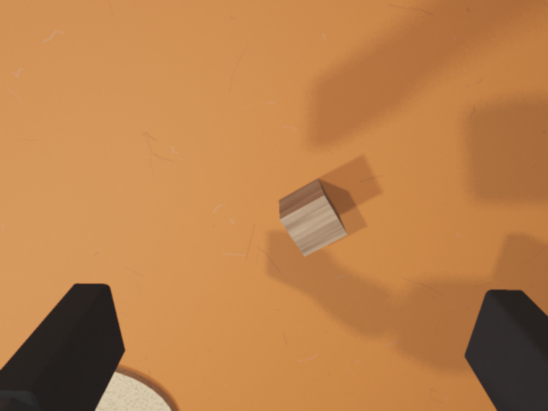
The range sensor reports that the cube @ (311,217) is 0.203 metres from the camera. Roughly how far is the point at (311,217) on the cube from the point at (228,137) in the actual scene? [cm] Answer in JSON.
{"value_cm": 7.2}
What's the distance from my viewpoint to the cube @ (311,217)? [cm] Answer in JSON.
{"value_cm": 20.3}
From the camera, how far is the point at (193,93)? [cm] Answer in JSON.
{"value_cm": 20.3}
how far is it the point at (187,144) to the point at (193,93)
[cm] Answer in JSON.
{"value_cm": 3.1}
